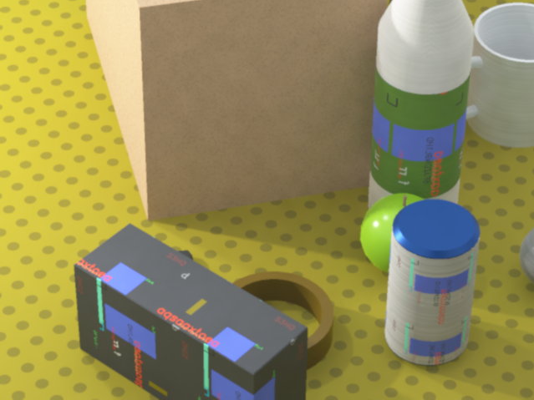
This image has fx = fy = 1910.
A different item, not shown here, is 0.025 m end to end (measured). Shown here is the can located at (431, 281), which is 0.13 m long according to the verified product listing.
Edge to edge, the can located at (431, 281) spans 0.06 m.
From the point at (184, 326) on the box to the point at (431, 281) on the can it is 0.19 m.
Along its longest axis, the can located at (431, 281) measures 0.13 m.
